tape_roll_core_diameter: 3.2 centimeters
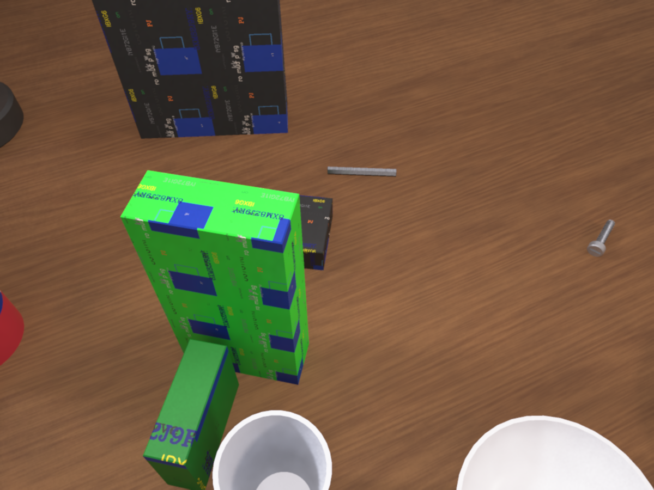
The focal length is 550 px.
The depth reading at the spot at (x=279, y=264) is 31.7 centimeters.
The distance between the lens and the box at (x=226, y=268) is 33.2 centimeters.
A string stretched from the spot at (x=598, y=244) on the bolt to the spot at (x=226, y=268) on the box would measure 36.7 centimeters.
